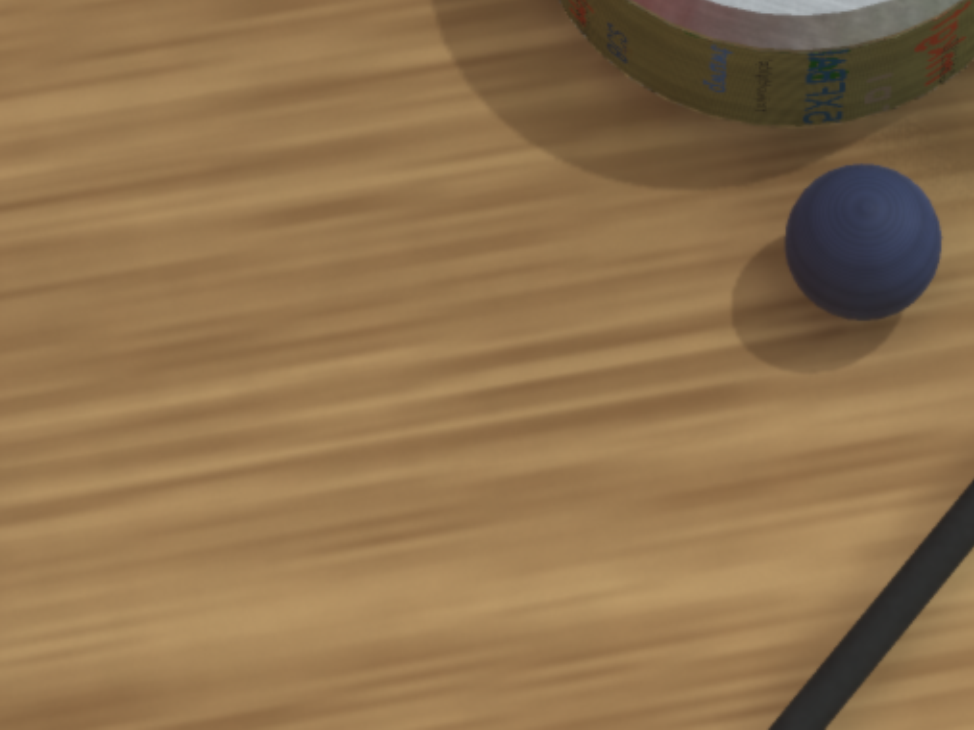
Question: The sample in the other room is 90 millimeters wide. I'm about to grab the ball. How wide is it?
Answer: approx. 24 millimeters

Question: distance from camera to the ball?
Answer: approx. 737 millimeters

